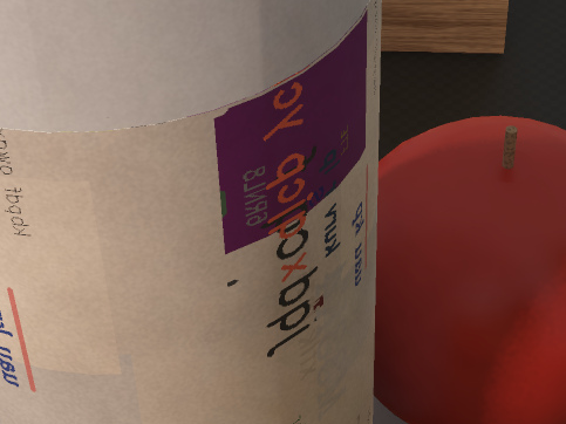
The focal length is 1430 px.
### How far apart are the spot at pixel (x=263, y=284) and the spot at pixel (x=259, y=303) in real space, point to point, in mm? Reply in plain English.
About 4 mm apart.

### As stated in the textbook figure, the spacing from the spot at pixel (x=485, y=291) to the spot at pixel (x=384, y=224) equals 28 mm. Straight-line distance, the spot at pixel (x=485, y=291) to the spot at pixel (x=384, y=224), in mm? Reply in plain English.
The answer is 28 mm.

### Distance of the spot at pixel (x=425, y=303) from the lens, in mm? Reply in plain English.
298 mm from the camera.

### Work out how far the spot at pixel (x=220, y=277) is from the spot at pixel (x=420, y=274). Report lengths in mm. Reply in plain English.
I get 91 mm.

